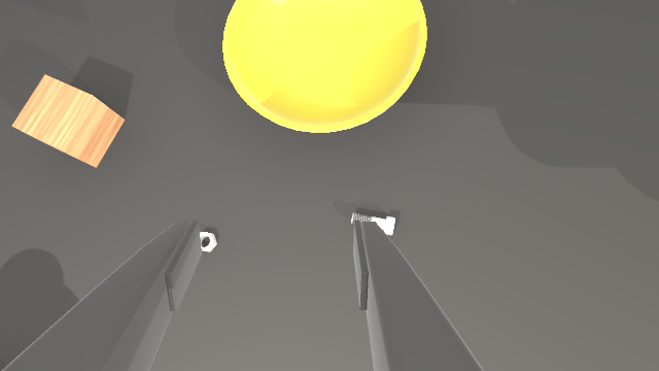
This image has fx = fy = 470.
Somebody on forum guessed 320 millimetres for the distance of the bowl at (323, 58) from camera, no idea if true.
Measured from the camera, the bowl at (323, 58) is 274 millimetres away.
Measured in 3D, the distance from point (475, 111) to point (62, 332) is 228 millimetres.
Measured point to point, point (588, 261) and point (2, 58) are 364 millimetres apart.
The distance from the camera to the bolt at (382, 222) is 242 millimetres.
